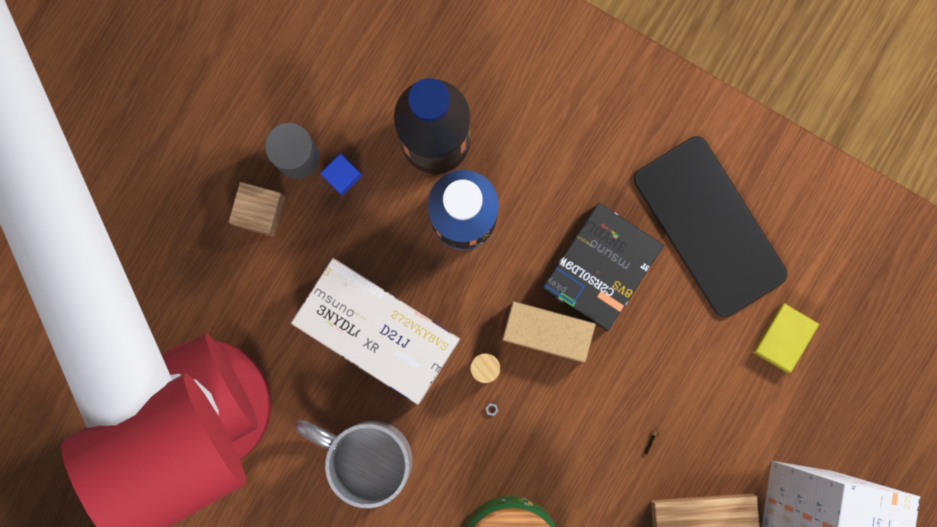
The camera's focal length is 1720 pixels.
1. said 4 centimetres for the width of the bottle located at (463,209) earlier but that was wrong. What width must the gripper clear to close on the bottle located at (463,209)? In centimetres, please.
6 centimetres.
